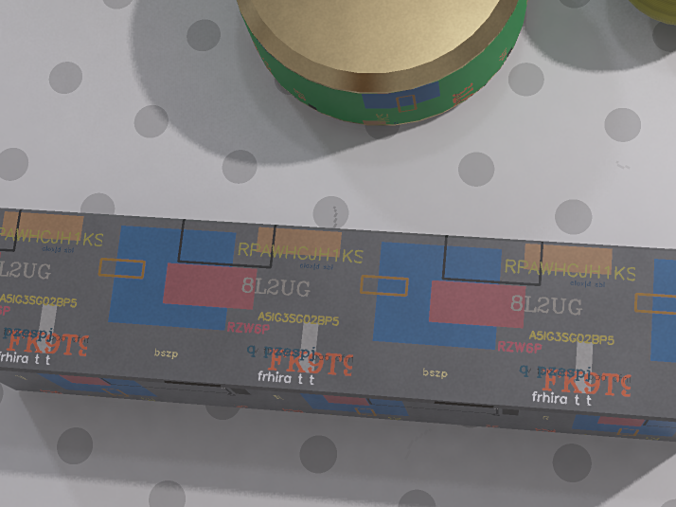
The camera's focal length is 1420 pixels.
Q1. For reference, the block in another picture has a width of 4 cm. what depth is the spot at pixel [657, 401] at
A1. about 35 cm

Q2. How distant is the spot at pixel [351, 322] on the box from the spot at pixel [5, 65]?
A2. about 15 cm

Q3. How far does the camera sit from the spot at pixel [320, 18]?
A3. about 39 cm

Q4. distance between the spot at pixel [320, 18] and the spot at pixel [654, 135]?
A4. about 10 cm

